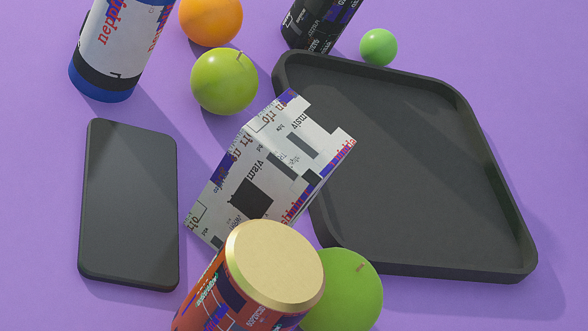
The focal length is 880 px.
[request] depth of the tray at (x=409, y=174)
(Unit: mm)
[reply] 893
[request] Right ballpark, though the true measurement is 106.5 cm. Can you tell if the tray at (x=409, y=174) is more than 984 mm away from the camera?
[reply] yes
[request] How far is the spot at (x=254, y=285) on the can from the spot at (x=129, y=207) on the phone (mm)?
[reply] 204
